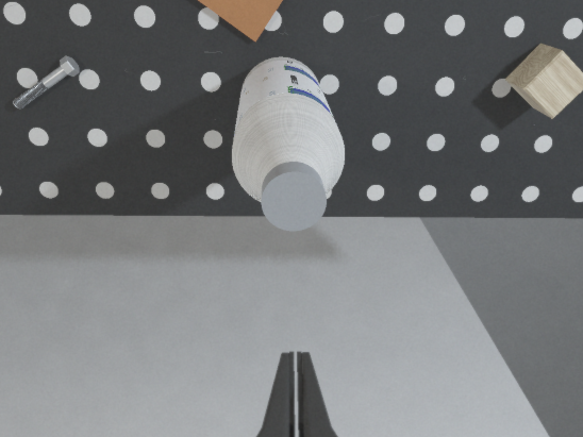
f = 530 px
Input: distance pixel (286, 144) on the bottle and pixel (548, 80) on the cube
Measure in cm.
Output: The Euclidean distance from pixel (286, 144) on the bottle to pixel (548, 80) on the cube measures 23.3cm.
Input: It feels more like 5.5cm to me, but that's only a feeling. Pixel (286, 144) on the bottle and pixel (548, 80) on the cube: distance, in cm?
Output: The direct distance between pixel (286, 144) on the bottle and pixel (548, 80) on the cube works out to 23.3cm.
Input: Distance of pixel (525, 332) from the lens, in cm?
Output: The camera sees pixel (525, 332) at a depth of 174.7cm.
